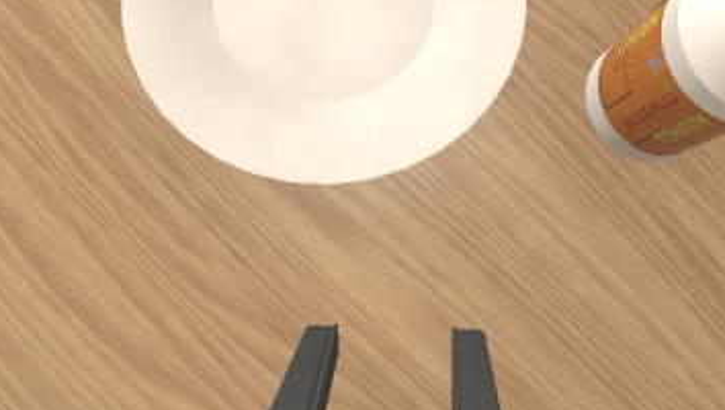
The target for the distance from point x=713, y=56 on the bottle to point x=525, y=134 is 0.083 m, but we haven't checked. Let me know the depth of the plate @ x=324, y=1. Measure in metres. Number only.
0.299
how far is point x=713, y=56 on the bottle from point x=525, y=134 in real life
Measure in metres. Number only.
0.104
